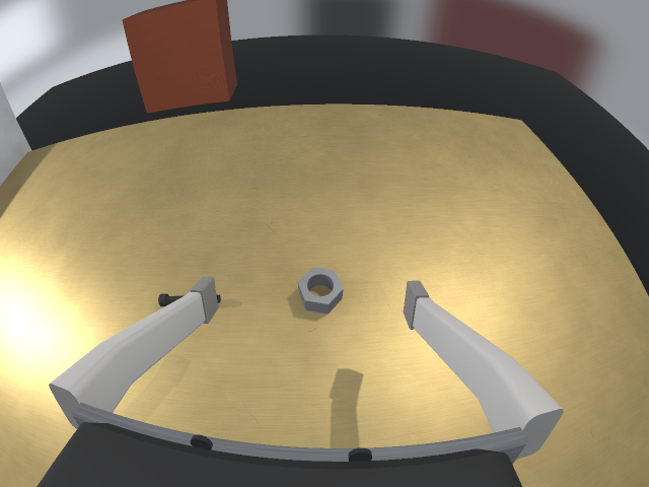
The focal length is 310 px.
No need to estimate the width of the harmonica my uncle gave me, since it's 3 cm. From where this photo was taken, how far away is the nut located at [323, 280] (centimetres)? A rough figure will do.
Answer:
21
